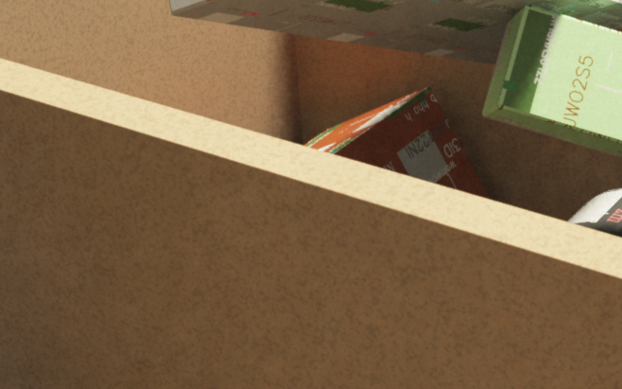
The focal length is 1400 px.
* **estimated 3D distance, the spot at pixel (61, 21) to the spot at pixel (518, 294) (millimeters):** 276
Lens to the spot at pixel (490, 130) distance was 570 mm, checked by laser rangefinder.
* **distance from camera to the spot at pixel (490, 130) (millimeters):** 570
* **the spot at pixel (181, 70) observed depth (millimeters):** 557
